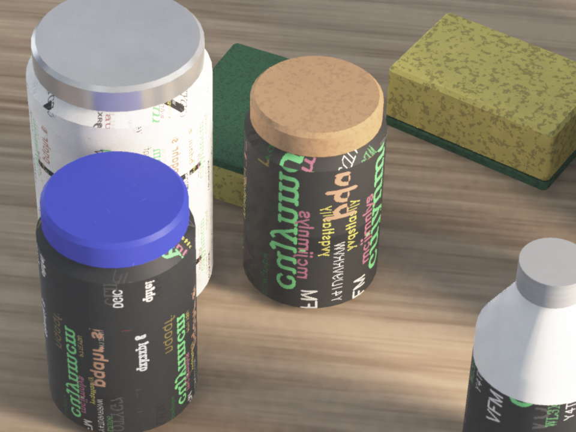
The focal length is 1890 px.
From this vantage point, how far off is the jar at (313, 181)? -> 90.5 cm
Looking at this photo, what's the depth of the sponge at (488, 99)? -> 103.6 cm
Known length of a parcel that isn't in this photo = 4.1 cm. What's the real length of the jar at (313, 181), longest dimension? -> 12.8 cm
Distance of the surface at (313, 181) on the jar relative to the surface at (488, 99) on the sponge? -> 17 cm
